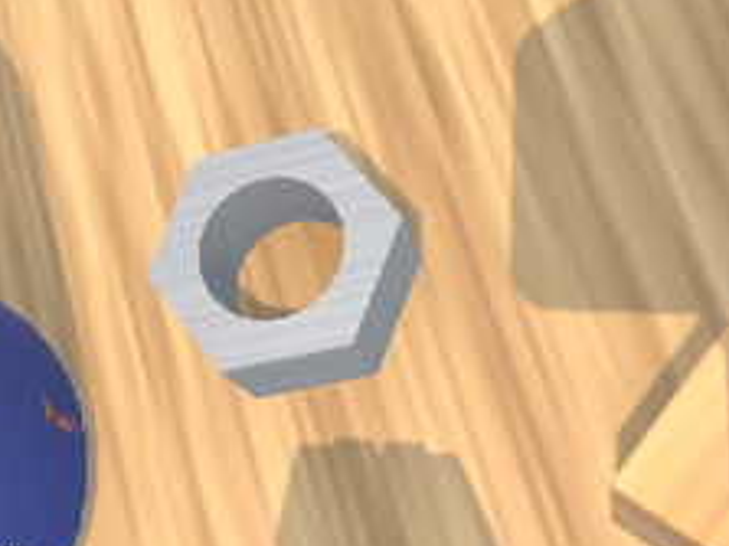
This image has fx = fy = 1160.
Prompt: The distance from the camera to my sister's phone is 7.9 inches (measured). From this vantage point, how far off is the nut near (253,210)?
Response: 6.7 inches

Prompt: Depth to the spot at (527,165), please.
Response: 6.9 inches

